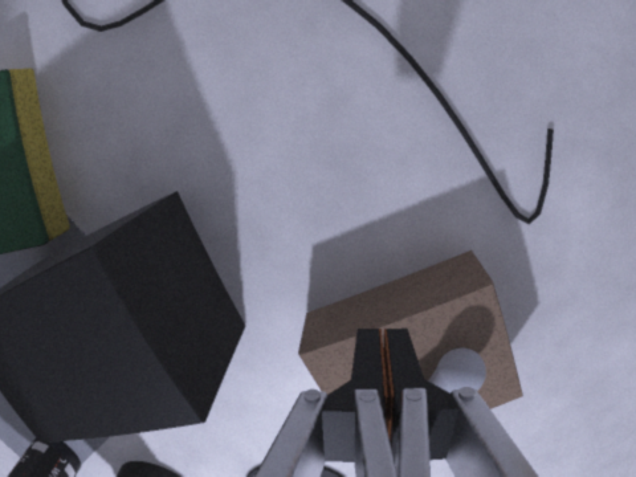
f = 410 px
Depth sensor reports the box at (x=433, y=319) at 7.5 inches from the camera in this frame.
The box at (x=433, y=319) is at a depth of 7.5 inches.
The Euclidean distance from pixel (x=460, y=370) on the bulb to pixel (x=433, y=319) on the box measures 1.1 inches.
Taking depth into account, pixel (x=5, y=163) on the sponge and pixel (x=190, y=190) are 4.8 inches apart.
